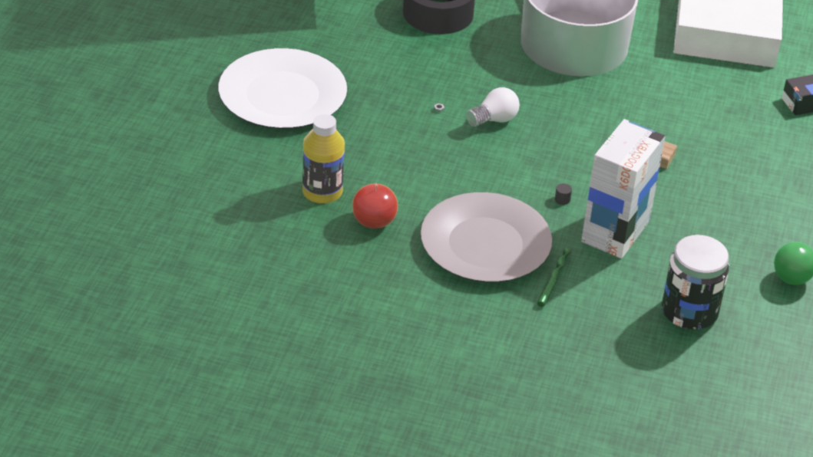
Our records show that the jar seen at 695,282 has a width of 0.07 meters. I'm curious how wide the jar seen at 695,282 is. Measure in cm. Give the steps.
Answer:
Physical size = 7.0 cm (your figure)
No estimate is needed, so the answer is 7.0 cm.
